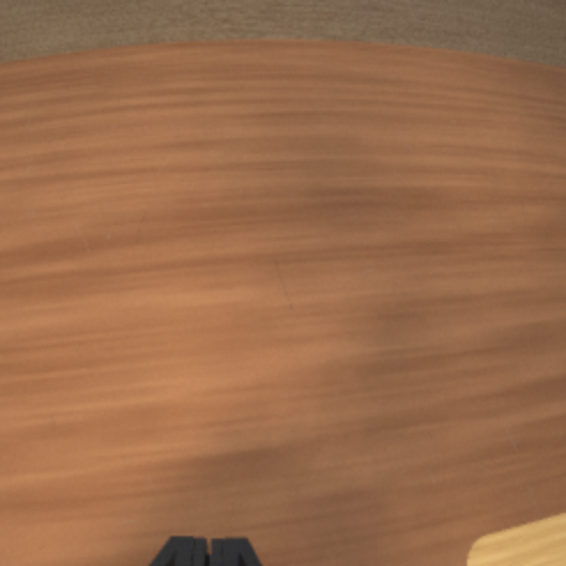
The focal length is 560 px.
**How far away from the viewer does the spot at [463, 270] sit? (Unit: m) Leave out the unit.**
0.218

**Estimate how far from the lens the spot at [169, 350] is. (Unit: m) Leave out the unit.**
0.182

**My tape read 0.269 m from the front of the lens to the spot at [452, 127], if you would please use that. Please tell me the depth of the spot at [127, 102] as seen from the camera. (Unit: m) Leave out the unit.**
0.249

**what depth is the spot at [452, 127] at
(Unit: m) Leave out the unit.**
0.269

